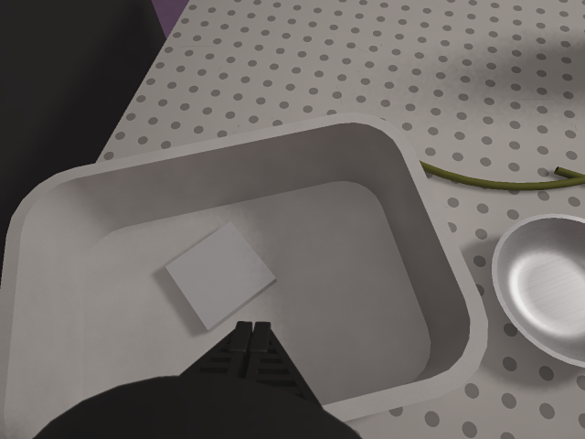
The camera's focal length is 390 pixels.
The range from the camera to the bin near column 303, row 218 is 27.9 cm.
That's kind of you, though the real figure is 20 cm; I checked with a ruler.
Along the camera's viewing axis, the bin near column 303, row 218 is 20 cm out.
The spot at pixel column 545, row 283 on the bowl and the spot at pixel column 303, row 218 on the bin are 11.6 cm apart.
